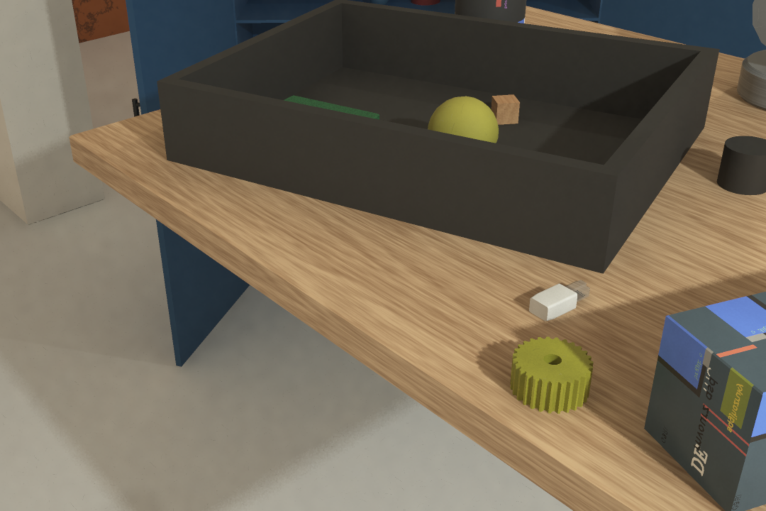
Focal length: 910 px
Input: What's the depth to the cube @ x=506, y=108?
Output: About 85.8 centimeters.
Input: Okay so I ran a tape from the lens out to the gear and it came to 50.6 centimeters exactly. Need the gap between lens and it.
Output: 50.6 centimeters.
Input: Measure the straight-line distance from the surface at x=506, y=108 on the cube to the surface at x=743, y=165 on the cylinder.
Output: About 22.1 centimeters.
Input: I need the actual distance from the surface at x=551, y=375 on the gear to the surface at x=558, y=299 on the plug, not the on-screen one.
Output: About 9.3 centimeters.
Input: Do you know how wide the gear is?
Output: About 4.3 centimeters.
